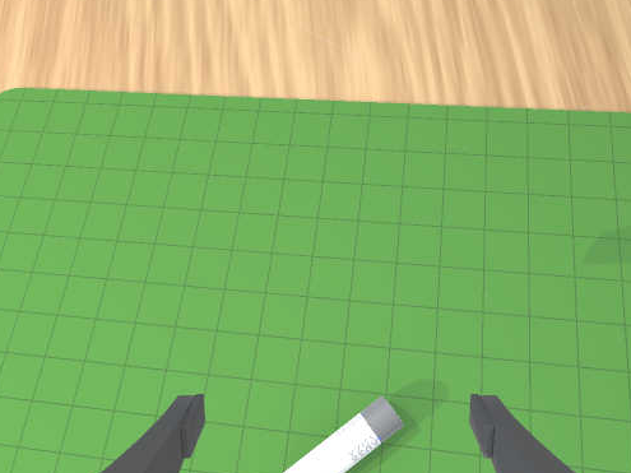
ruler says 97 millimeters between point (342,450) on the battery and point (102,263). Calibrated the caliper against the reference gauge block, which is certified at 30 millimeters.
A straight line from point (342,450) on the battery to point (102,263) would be 97 millimeters long.
